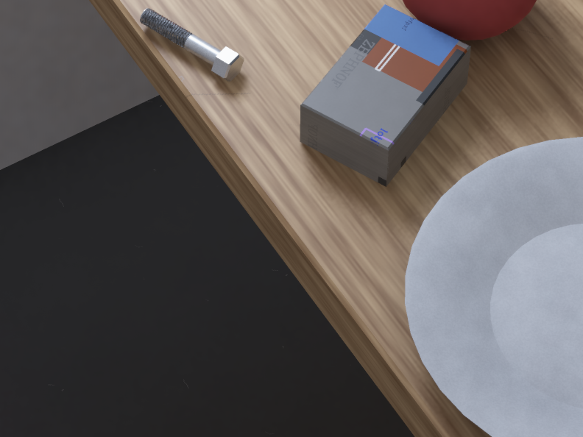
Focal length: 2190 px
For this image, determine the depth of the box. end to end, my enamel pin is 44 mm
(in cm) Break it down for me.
Real size ≈ 7.3 cm
Endpoints: (333, 158), (435, 28)
Size in pixels = √((435 − 333)² + (158 − 28)²) = 165 px
Depth = focal length × real size ÷ size in pixels = 2190 × 7.3 ÷ 165 = 96.9 cm
